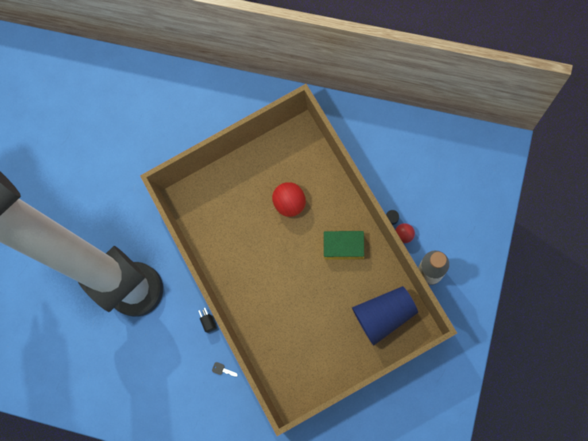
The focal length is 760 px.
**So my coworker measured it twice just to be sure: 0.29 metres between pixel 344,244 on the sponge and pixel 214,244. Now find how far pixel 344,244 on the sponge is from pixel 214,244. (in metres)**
0.29 metres

